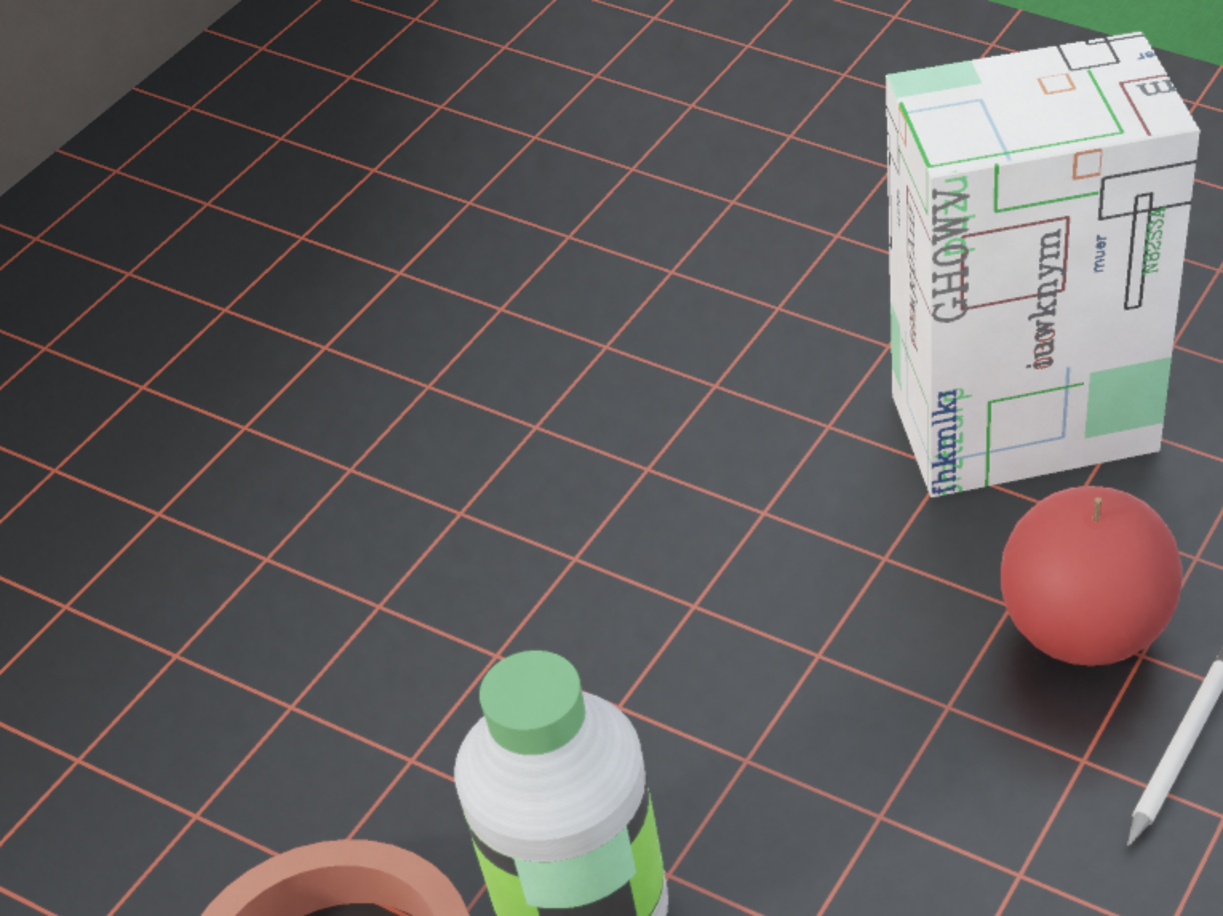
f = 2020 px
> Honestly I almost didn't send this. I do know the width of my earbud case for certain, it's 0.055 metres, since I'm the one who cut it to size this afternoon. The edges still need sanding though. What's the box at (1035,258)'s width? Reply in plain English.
Measured across, the box at (1035,258) comes to 0.111 metres.
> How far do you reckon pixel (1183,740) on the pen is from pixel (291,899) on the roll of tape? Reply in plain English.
In the real scene, pixel (1183,740) on the pen and pixel (291,899) on the roll of tape are separated by 0.318 metres, point to point.
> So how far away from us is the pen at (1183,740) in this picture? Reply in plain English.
The camera sees the pen at (1183,740) at a depth of 0.735 metres.
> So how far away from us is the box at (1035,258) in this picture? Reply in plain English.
The box at (1035,258) sits 0.738 metres from the camera.
